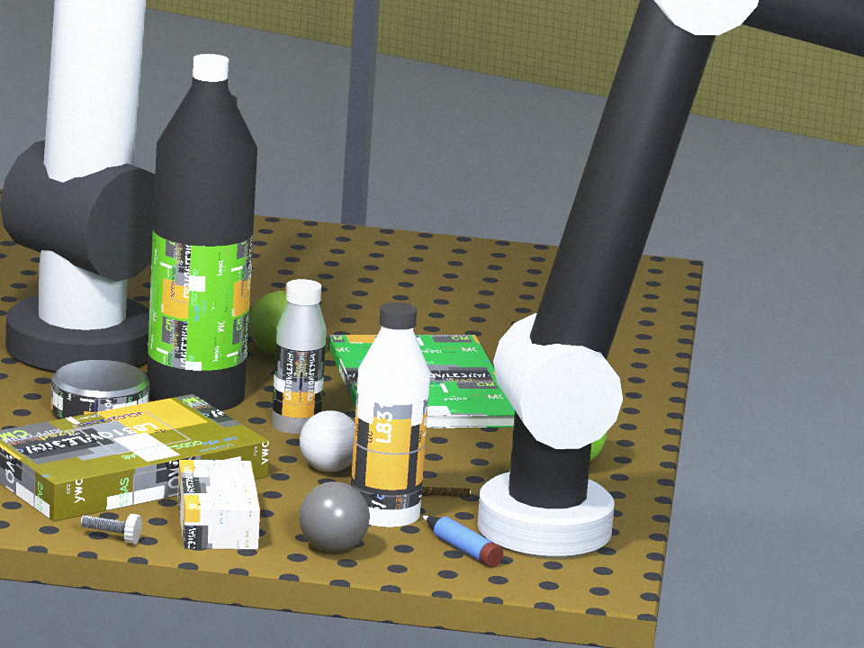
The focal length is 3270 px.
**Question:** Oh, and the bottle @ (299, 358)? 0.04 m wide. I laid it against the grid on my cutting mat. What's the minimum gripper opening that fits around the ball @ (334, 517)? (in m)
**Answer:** 0.05 m

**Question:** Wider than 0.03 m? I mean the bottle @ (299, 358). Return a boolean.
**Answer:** True

